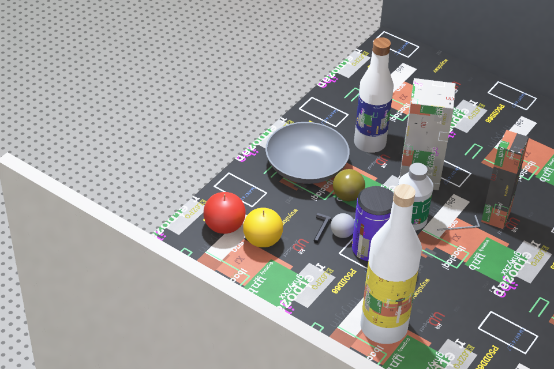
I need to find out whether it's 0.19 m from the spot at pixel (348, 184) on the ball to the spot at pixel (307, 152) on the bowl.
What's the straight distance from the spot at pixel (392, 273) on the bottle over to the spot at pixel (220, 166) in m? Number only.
1.64
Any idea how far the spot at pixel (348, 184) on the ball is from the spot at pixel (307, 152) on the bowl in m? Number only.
0.15
